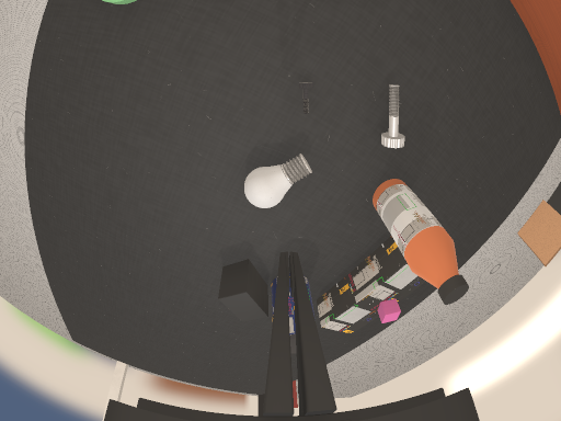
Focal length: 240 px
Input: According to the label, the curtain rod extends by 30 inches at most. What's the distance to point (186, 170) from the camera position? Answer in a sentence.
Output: The depth at point (186, 170) is 11.3 inches.
